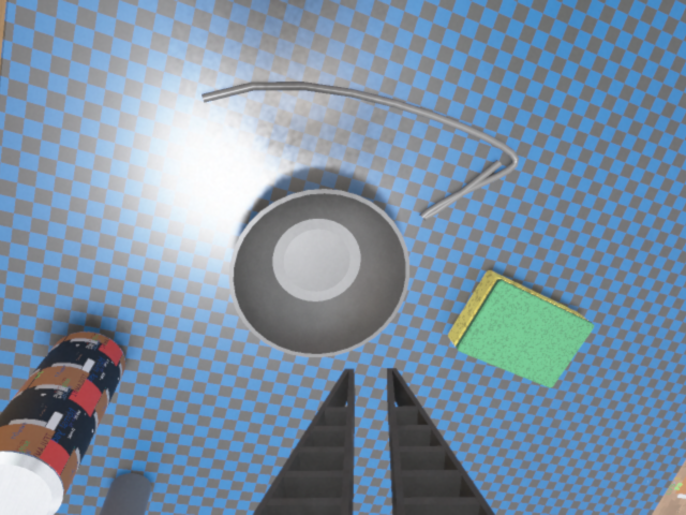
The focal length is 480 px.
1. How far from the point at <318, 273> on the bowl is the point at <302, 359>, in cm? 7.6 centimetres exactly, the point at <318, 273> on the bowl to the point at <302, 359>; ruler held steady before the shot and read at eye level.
7.6 centimetres
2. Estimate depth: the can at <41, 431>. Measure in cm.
25.1 centimetres
